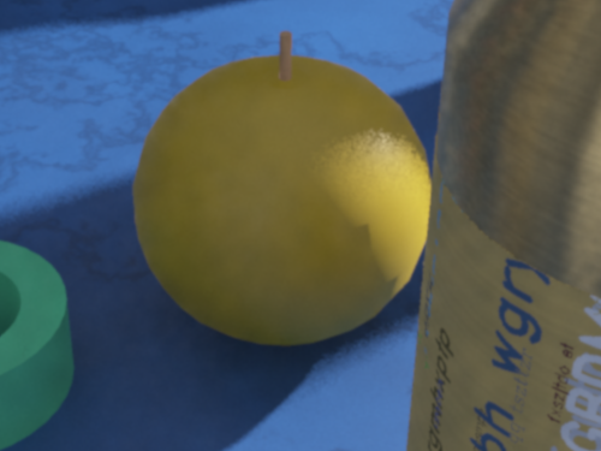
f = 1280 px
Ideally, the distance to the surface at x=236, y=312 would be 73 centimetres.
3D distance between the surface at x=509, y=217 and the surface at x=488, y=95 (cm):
1.4
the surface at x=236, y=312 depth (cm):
26
